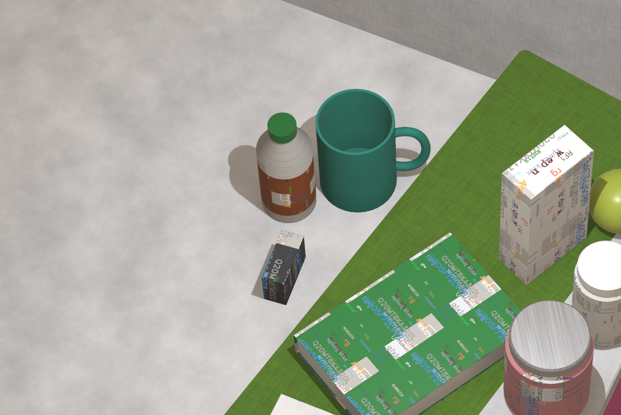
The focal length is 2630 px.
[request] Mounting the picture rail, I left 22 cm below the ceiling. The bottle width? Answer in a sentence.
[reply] Edge to edge, the bottle spans 6 cm.
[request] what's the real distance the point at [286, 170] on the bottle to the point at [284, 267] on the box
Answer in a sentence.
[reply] The Euclidean distance from the point at [286, 170] on the bottle to the point at [284, 267] on the box measures 10 cm.
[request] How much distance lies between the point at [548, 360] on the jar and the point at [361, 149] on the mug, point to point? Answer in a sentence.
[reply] From the point at [548, 360] on the jar to the point at [361, 149] on the mug it is 39 cm.
